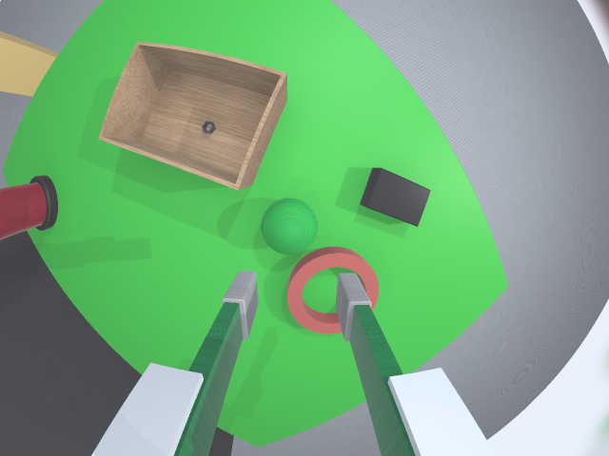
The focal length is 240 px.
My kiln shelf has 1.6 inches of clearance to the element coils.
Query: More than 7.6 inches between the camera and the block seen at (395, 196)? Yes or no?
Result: Yes
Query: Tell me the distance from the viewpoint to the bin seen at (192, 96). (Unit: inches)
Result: 8.9 inches, roughly.
